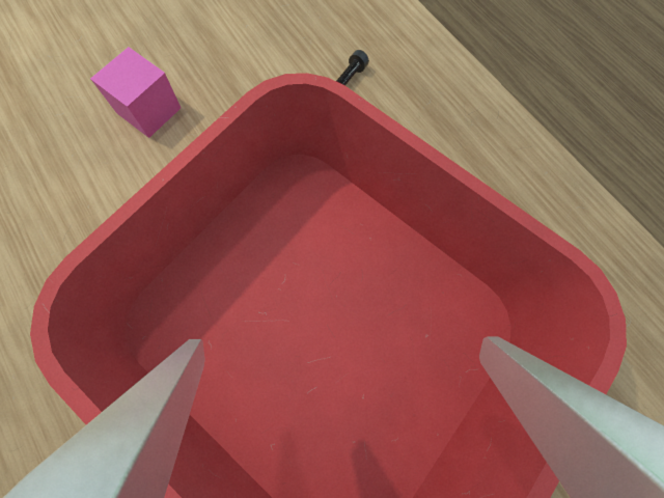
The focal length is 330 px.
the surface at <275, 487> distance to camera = 7.3 inches
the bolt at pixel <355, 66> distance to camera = 10.5 inches
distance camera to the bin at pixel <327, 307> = 8.6 inches
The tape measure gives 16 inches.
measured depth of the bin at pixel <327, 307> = 16 inches
